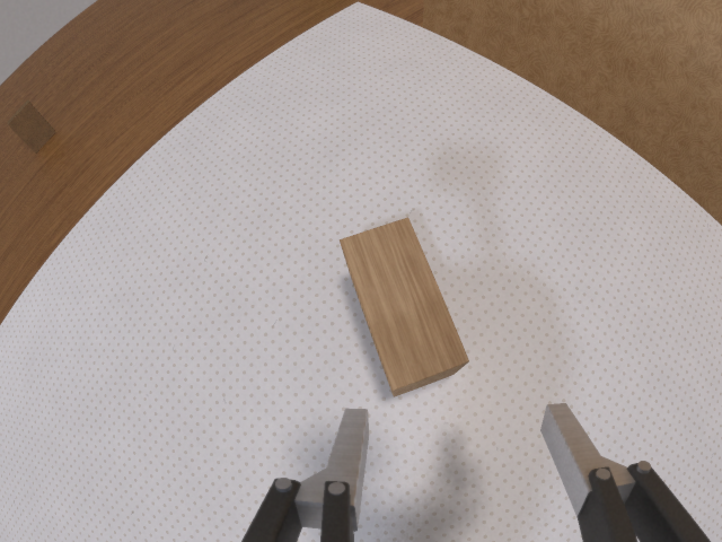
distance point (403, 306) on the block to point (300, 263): 127 mm.
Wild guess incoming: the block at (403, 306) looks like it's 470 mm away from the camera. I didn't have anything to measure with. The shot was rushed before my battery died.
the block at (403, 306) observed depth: 243 mm.
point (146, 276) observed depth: 349 mm.
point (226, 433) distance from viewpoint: 289 mm.
